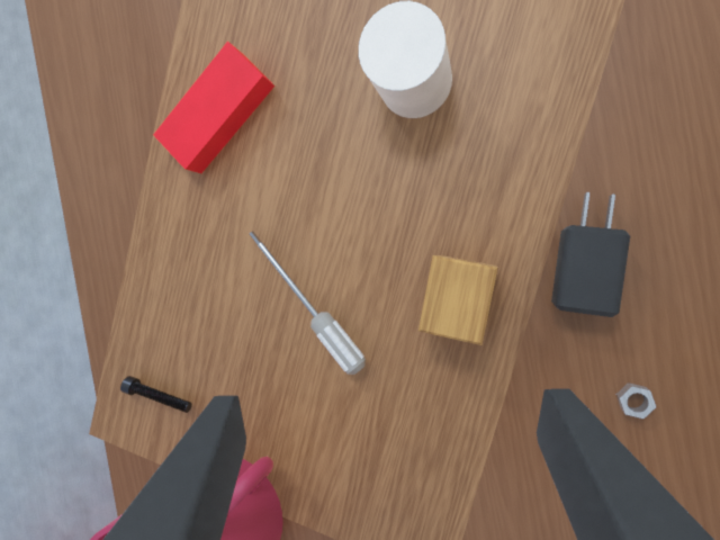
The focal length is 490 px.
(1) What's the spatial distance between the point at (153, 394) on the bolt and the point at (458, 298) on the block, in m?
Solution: ~0.227 m
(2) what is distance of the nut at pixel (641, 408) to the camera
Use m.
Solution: ~0.274 m
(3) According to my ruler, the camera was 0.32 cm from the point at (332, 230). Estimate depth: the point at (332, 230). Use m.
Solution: I think there's been a mix-up: it looks like 0.32 m, not 0.32 cm.
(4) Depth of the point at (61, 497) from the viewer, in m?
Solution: ~1.146 m
